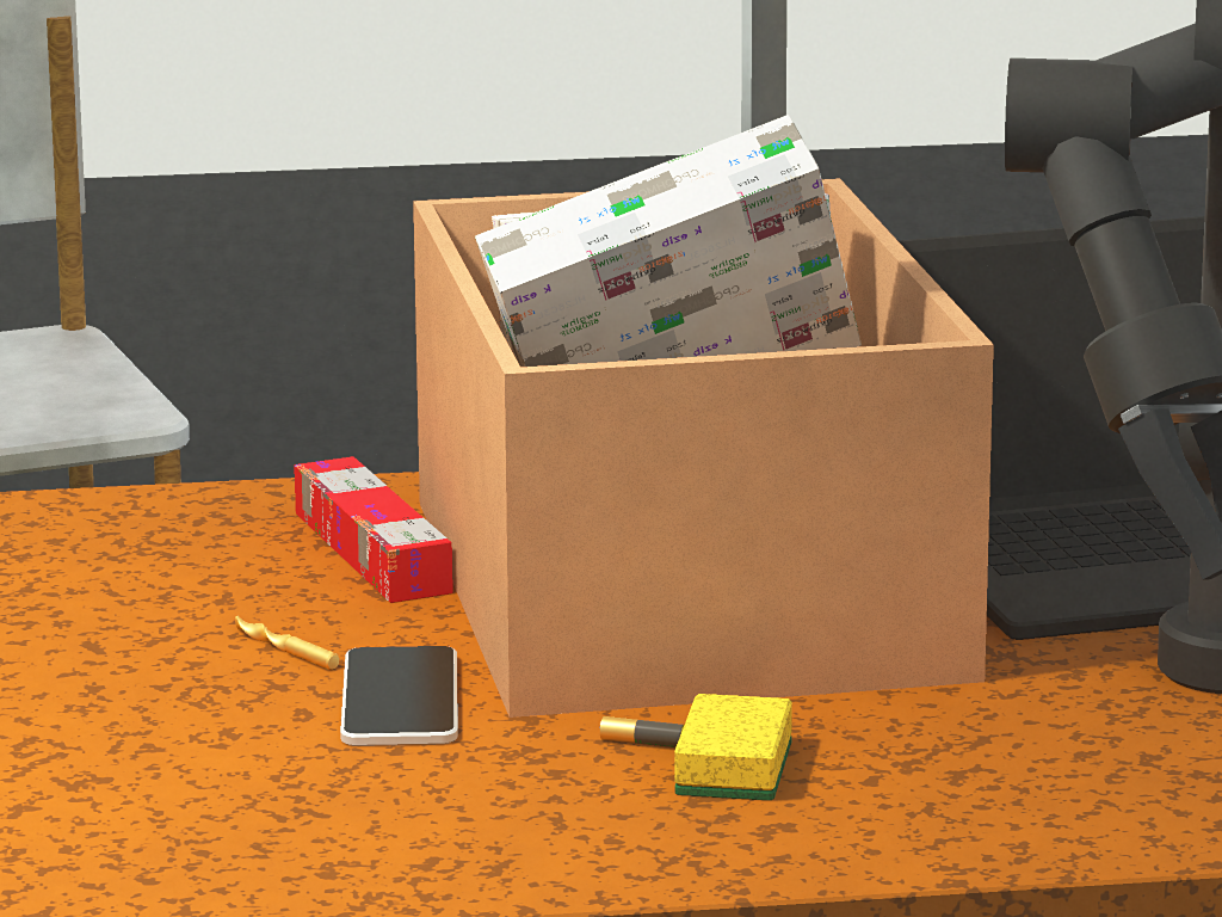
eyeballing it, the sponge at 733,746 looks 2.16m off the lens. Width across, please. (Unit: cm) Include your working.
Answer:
Depth ≈ 239.1 cm
Opposite edges: (678, 743), (788, 750)
Span in pixels = √((788 − 678)² + (750 − 743)²) = 110 px
Focal length ≈ 4090 px
Physical span = depth × span in pixels ÷ focal length = 239.1 × 110 ÷ 4090 = 6.4 cm
